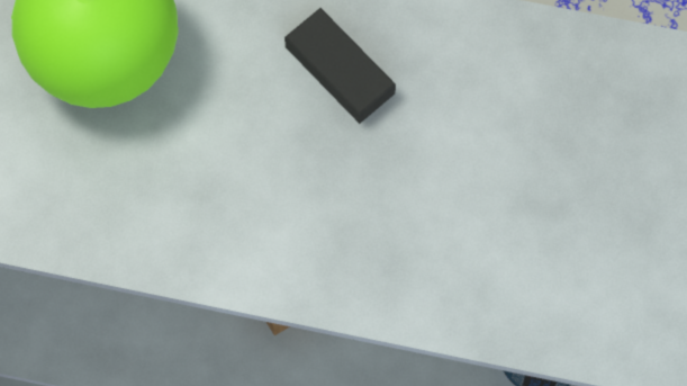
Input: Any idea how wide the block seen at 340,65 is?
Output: about 1.1 in
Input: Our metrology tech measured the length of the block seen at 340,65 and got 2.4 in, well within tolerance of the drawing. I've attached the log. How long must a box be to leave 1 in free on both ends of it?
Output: 4.4 in
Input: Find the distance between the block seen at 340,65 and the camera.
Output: about 43.3 in
